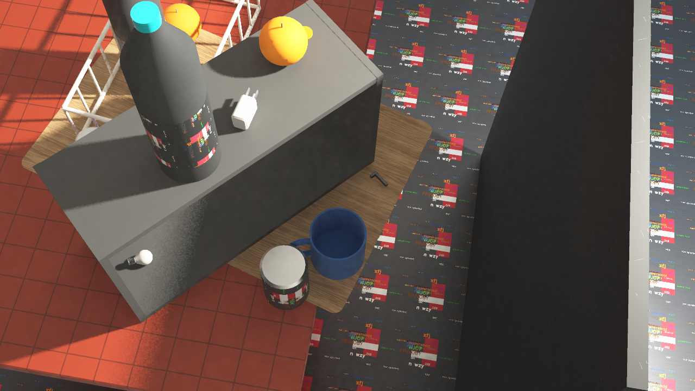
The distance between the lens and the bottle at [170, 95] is 0.92 metres.
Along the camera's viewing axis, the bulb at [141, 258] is 1.32 metres out.
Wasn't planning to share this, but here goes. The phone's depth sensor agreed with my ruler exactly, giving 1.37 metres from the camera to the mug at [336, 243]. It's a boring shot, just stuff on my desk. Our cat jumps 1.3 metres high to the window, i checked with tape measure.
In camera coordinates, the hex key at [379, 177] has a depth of 1.42 metres.
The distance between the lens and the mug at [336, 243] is 1.37 metres.
